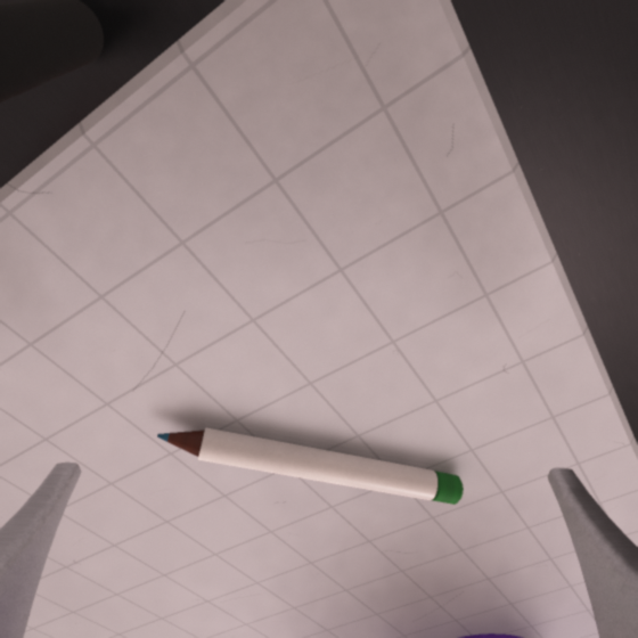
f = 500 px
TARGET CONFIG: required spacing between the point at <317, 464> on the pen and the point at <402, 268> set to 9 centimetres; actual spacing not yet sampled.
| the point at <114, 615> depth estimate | 21 centimetres. |
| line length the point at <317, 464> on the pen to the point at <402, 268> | 6 centimetres. |
